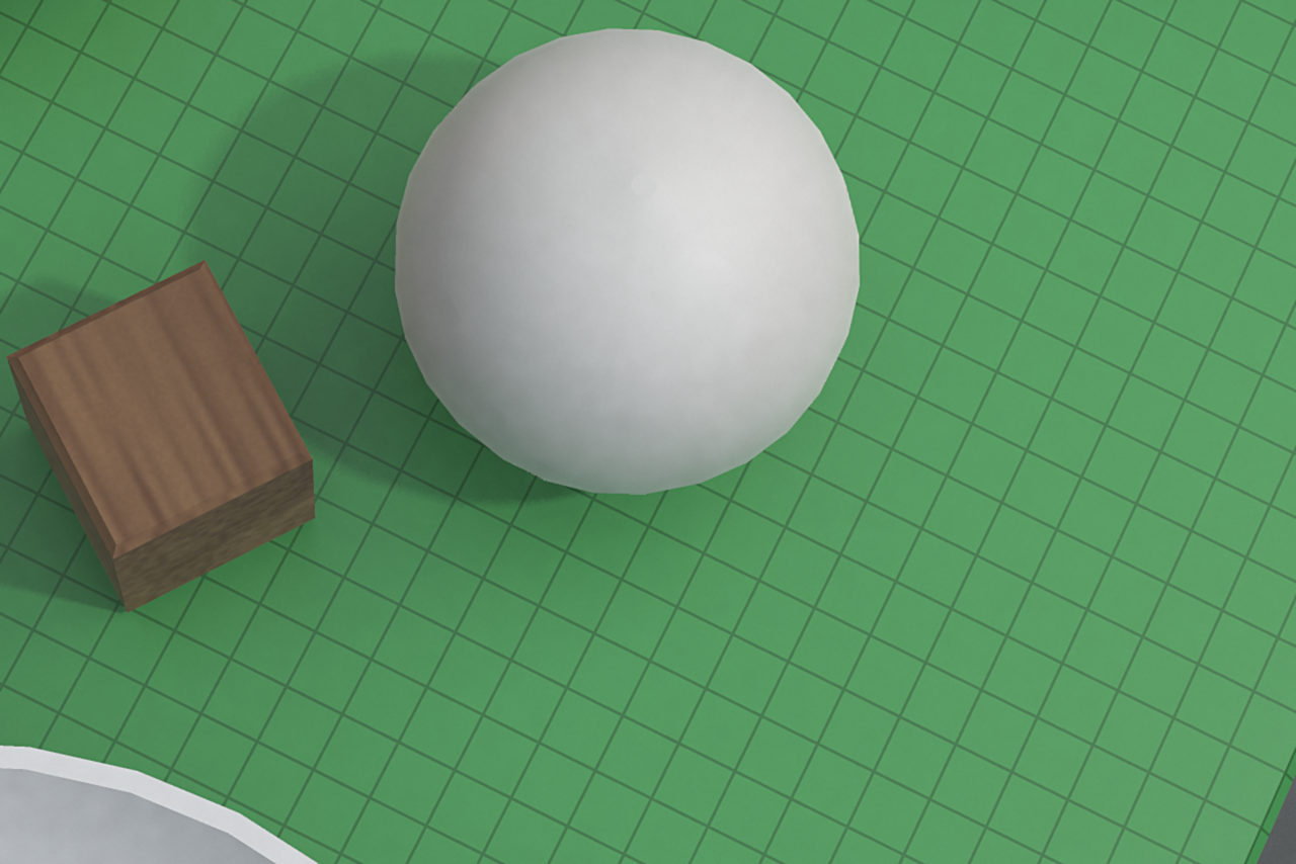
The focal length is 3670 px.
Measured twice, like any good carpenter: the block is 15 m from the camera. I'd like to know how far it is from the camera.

15 m can't be right. It looks like about 0.511 m.

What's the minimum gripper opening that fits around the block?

0.034 m

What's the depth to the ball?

0.493 m

